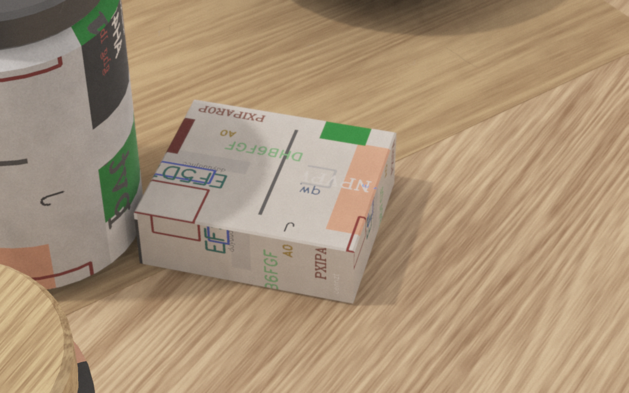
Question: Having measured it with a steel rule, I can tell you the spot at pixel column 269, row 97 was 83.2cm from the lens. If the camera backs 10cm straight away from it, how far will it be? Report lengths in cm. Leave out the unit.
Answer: 93.2

